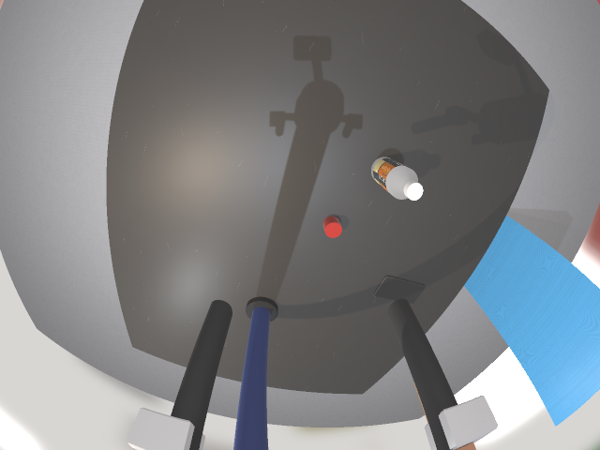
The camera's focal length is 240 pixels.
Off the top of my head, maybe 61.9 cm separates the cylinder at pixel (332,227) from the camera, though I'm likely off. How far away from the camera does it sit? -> The distance between the lens and the cylinder at pixel (332,227) is 49.6 cm.
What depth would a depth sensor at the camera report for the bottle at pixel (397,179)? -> The distance from the camera to the bottle at pixel (397,179) is 37 cm.
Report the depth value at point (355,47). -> Seen from the camera, point (355,47) lies at a depth of 36.4 cm.
